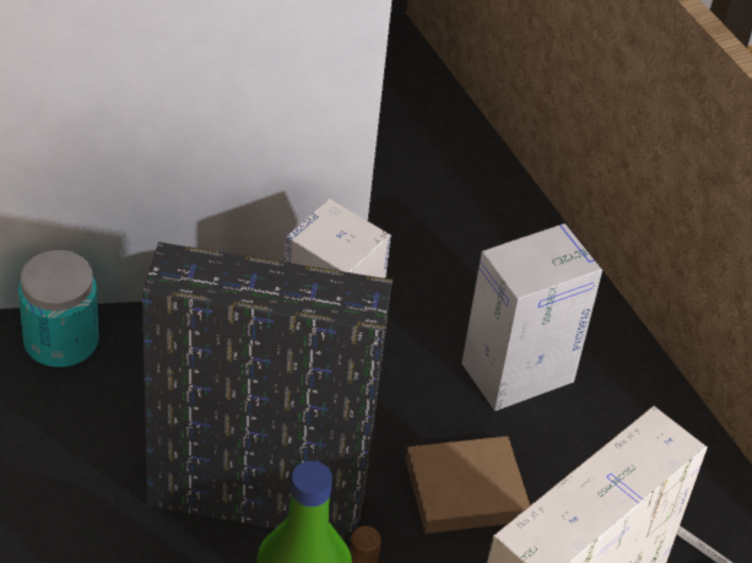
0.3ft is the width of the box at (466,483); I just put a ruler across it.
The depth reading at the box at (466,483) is 4.8ft.
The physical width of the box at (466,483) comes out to 0.3ft.
